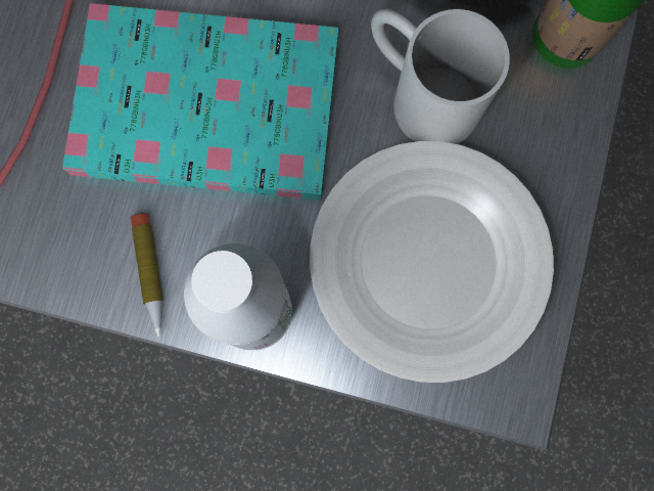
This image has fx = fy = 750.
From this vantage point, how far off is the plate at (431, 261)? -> roughly 54.6 cm
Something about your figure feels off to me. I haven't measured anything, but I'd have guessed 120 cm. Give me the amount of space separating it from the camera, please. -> roughly 54.6 cm
